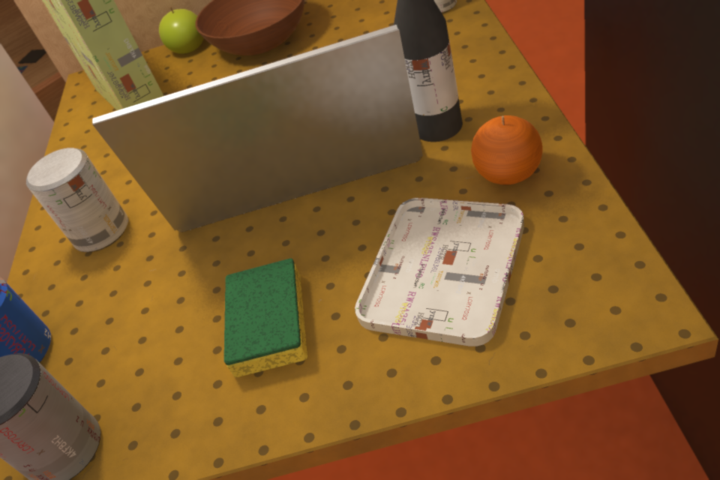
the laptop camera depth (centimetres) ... 72
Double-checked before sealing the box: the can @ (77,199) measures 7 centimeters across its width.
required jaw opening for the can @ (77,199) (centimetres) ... 7
